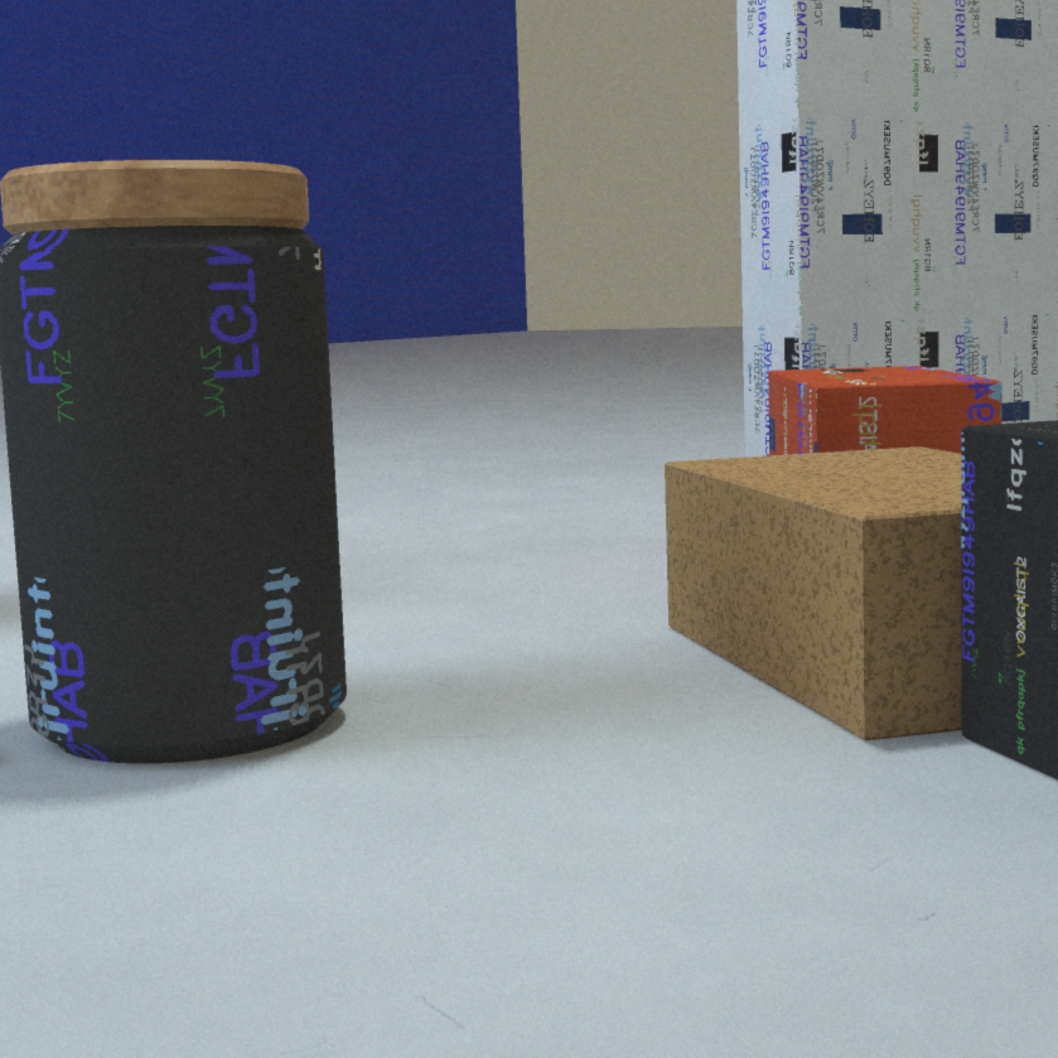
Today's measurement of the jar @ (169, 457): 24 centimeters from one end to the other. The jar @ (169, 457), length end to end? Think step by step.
Actual size ≈ 24.0 cm (given)
Answer: 24.0 cm
